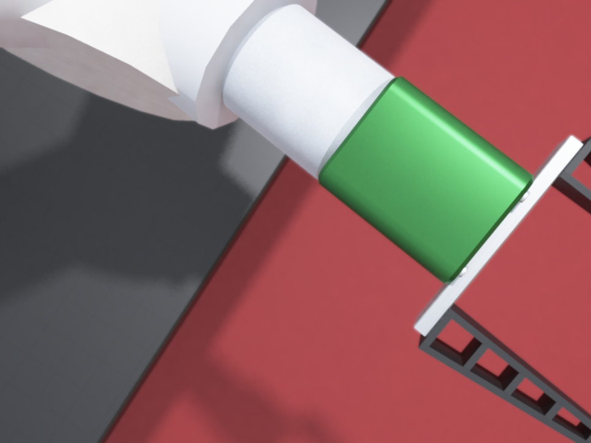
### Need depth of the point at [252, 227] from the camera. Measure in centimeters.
110.4 centimetres

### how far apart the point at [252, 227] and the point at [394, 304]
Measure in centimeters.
27.4 centimetres

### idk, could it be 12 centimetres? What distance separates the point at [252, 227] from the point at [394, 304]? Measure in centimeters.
27.4 centimetres

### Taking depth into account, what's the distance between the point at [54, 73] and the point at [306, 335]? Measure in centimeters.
82.9 centimetres

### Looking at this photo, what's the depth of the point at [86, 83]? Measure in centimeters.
30.3 centimetres

